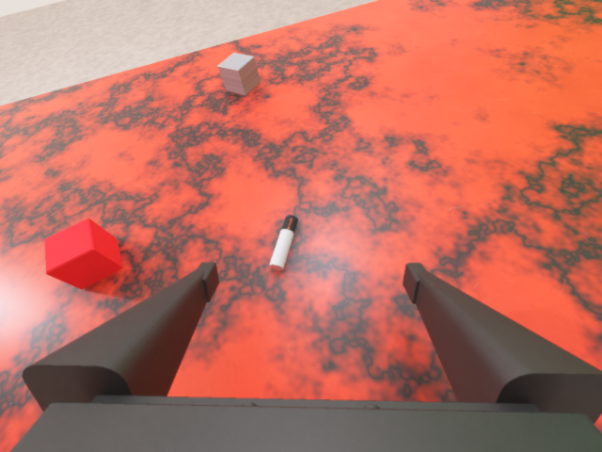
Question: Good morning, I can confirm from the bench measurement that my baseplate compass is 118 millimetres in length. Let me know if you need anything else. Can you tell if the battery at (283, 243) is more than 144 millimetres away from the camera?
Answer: Yep.

